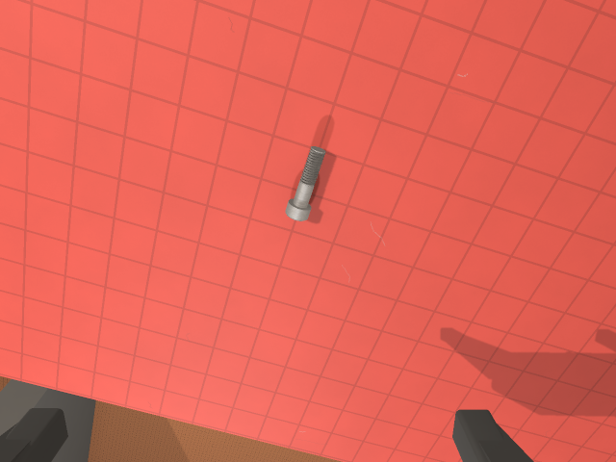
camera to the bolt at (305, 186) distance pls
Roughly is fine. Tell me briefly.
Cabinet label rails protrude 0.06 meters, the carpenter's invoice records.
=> 0.27 meters.
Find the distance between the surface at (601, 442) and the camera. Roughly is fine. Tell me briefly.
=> About 0.38 meters.
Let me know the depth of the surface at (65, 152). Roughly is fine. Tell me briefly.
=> Roughly 0.28 meters from the viewpoint.
